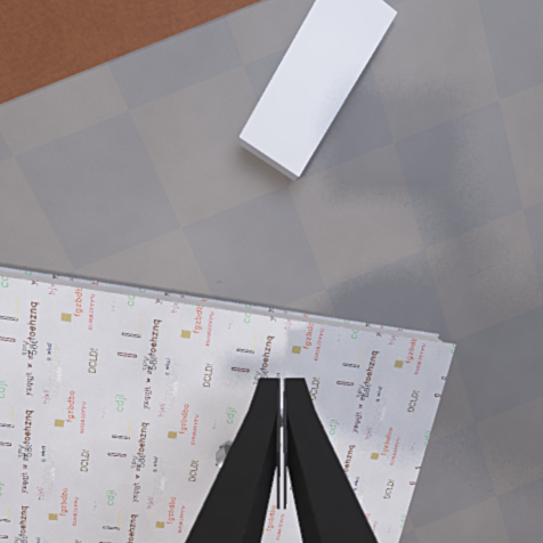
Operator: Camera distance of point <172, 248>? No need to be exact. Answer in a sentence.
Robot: In camera coordinates, point <172, 248> has a depth of 16 cm.
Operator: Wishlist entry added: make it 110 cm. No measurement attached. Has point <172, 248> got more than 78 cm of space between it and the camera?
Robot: nope
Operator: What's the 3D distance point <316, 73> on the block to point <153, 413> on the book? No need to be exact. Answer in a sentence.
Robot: Point <316, 73> on the block and point <153, 413> on the book are 17 cm apart.
